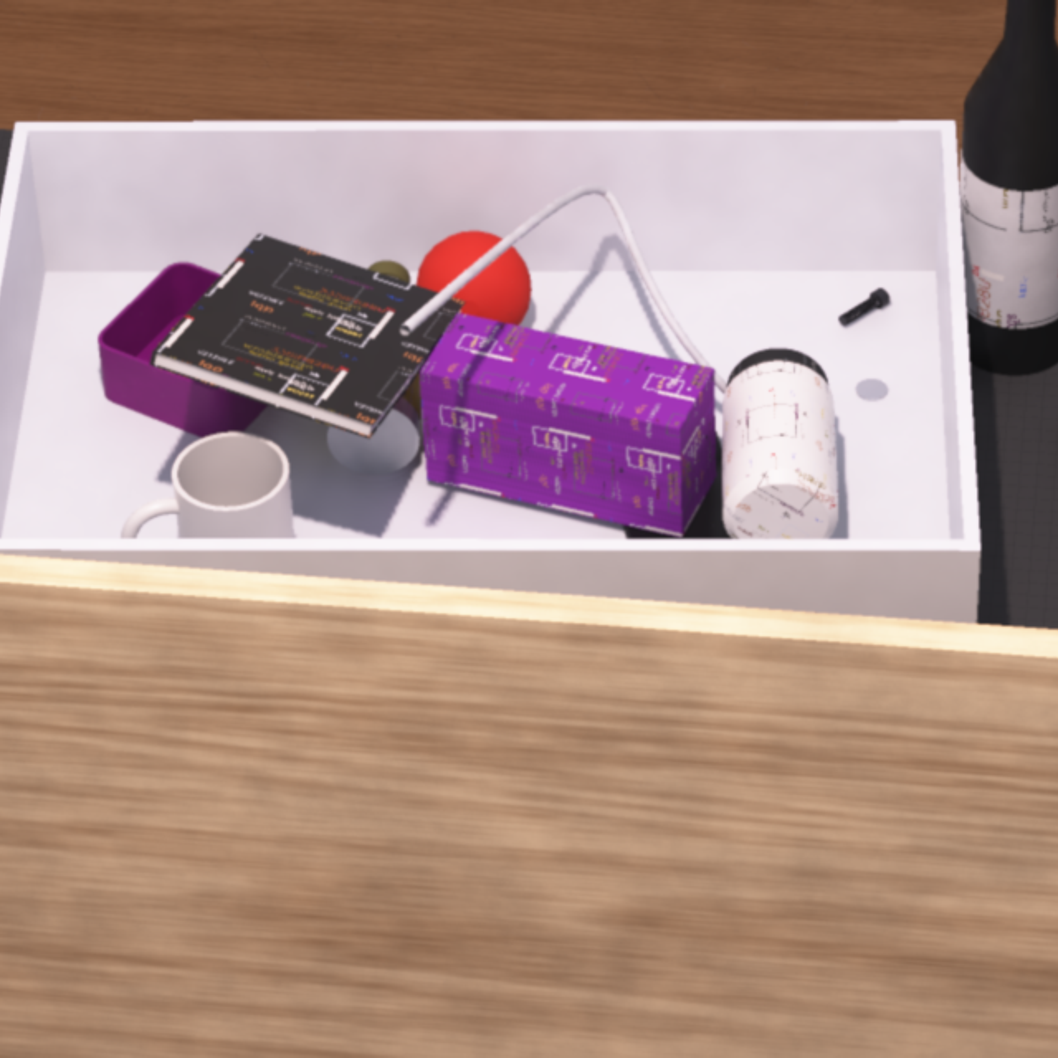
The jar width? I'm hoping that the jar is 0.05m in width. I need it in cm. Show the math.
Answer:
Distance ≈ 282.0 cm
Opposite edges: (723, 443), (835, 443)
Apparent size = 835 − 723 = 112 px
Focal length ≈ 4680 px
Physical size = distance × apparent size ÷ focal length = 282.0 × 112 ÷ 4680 = 6.7 cm
